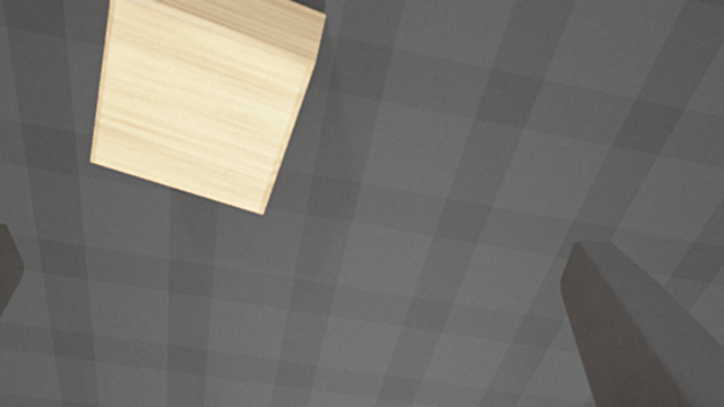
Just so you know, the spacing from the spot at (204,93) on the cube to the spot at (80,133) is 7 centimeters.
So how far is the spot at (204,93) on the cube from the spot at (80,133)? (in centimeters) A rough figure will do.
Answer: 7
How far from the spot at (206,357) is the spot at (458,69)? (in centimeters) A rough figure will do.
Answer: 14
